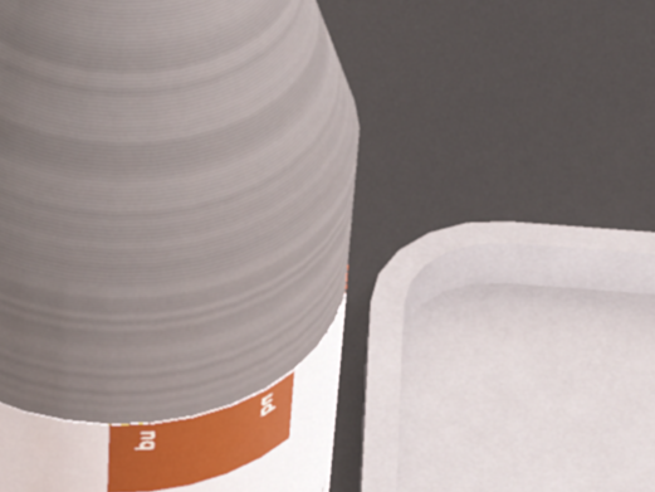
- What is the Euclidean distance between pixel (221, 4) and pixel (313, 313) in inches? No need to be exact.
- The distance is about 2 inches.
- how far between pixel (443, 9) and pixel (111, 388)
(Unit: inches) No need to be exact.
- My estimate is 11 inches.
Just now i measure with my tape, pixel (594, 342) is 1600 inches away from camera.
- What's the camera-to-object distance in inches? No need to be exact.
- 1600 inches can't be right. It looks like about 24 inches.
